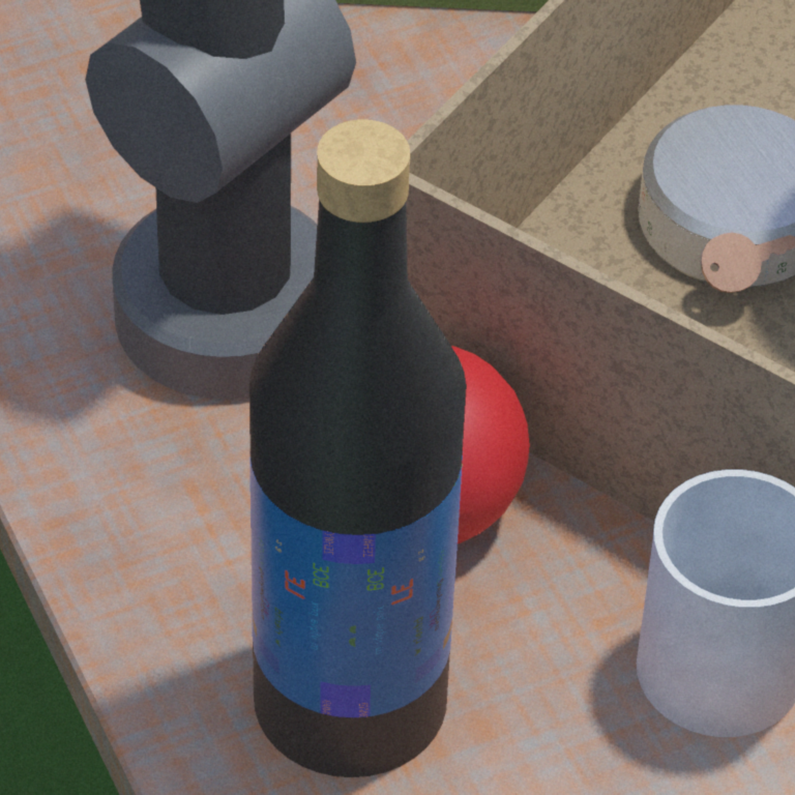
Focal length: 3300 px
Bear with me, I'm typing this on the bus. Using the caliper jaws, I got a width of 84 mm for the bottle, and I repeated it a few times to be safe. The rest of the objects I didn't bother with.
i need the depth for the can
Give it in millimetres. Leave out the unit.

1605

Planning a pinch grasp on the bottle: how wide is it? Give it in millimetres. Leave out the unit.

84

